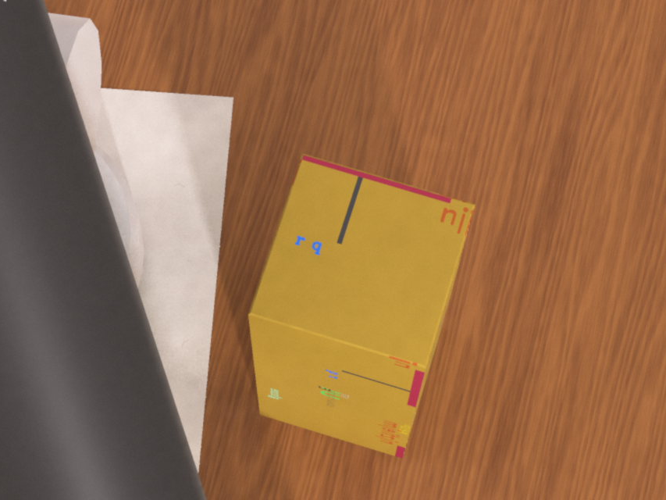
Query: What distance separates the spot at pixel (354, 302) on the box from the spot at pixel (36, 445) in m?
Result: 0.157
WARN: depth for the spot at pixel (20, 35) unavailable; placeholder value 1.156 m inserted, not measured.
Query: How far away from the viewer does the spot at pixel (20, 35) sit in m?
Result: 0.597
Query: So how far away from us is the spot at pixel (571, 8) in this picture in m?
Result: 0.979
